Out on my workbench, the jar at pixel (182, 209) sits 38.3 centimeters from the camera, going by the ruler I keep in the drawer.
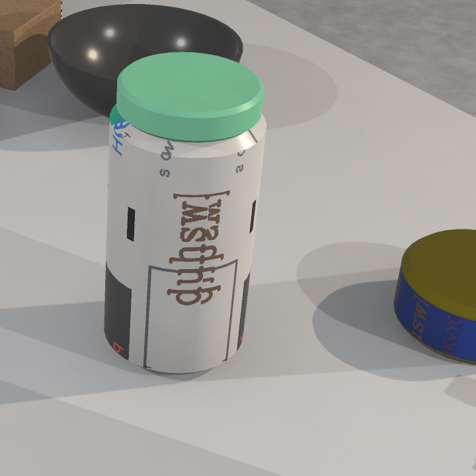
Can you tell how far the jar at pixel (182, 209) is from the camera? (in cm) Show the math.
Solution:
Distance ~ 38.3 cm (given)
There's nothing to calculate: the depth is 38.3 cm.
